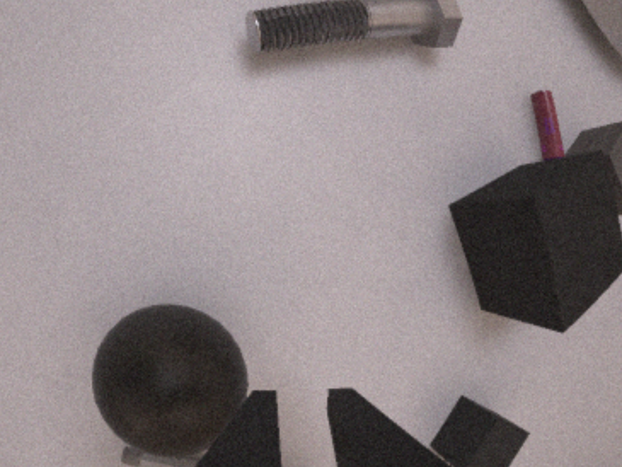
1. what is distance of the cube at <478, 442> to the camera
6.5 in
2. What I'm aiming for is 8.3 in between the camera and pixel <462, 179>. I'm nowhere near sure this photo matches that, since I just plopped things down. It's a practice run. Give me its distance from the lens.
7.5 in
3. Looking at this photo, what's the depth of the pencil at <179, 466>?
5.9 in
